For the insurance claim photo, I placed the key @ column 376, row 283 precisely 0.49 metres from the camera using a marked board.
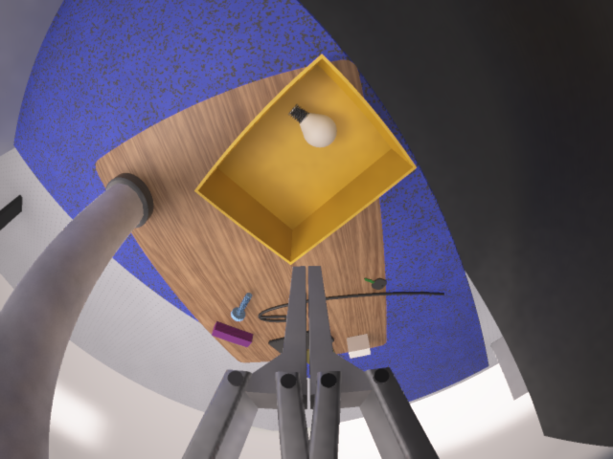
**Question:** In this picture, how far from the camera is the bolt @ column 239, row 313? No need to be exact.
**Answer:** 0.51 metres.

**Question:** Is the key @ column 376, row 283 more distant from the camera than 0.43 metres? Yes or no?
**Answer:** yes

